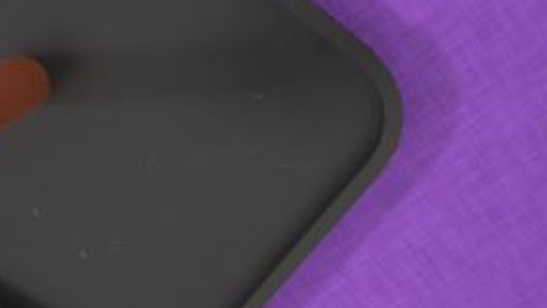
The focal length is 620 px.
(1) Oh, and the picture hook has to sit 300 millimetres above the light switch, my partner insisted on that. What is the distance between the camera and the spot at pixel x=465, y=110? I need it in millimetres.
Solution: 254 millimetres
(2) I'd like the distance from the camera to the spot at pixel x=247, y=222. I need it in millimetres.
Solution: 269 millimetres
